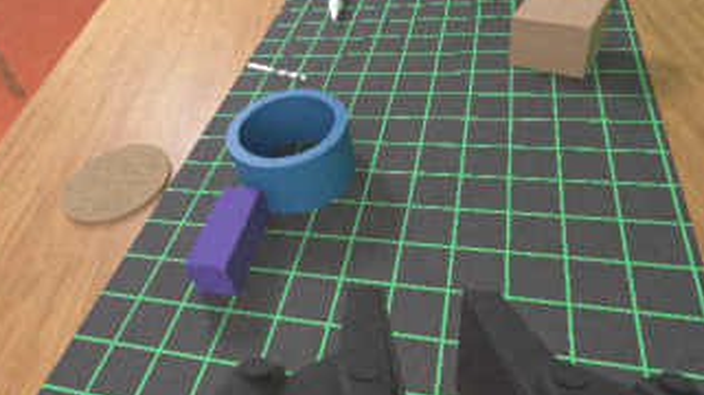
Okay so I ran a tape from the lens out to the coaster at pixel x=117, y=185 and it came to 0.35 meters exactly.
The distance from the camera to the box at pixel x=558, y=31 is 0.35 meters.
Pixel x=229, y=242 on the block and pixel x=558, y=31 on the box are 0.24 meters apart.
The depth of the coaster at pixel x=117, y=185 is 0.35 meters.
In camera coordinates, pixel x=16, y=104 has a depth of 1.8 meters.
